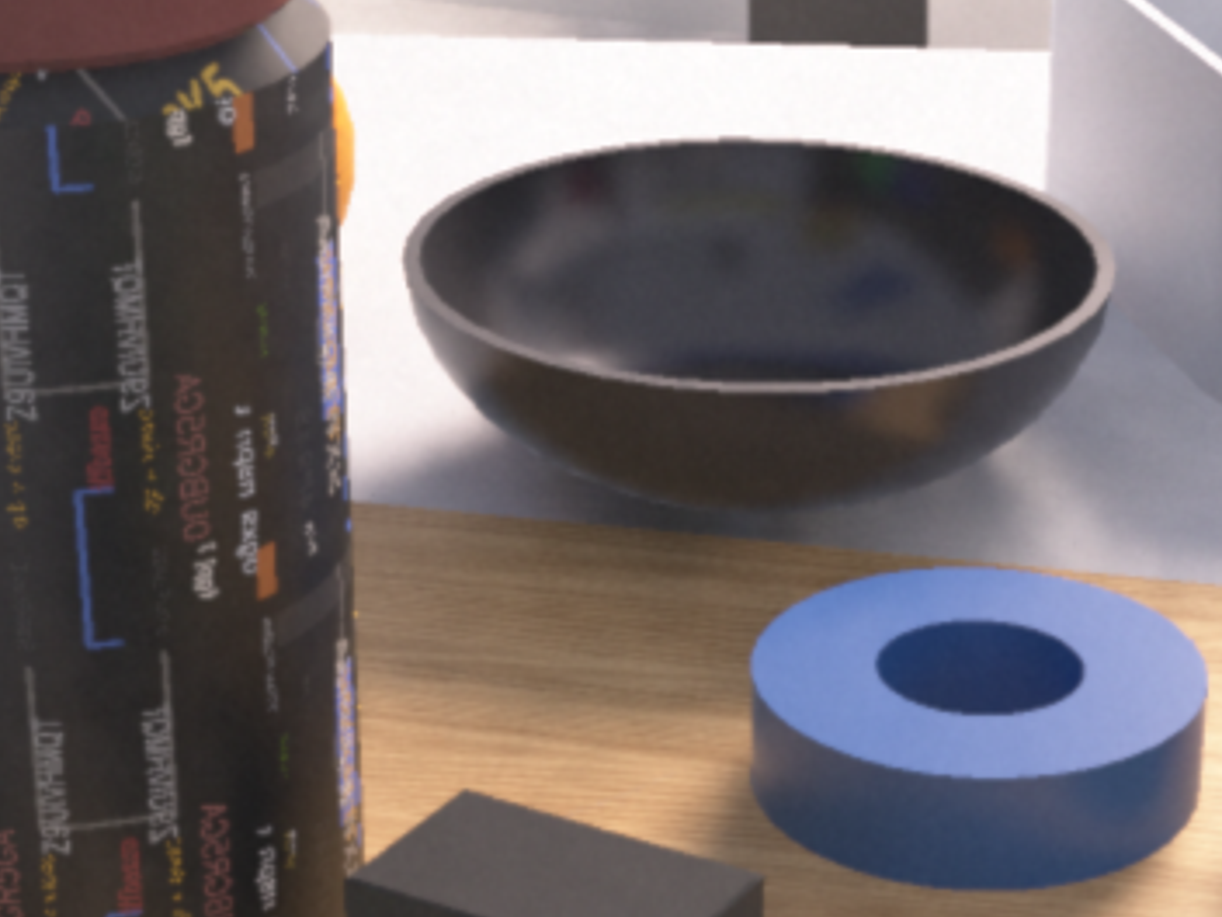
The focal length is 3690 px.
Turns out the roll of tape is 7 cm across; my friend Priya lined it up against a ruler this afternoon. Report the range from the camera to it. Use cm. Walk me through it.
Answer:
Actual size ≈ 7.0 cm (from the question)
Edge pixels: (751, 729), (1202, 729)
Apparent size = 1202 - 751 = 451 px
Distance = focal length × actual size / apparent size = 3690 × 7.0 / 451 = 57.3 cm
